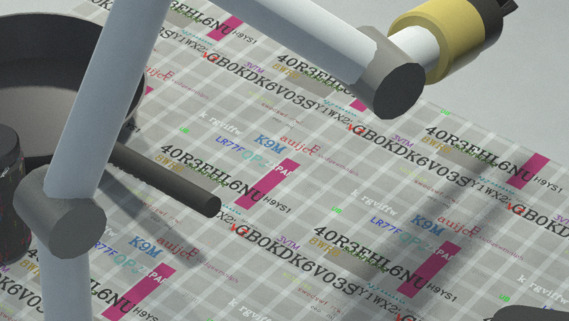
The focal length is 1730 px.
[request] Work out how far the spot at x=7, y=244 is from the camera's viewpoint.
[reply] 1.63 m.
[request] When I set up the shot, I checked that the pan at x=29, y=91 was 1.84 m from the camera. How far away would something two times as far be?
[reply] 3.68 m.
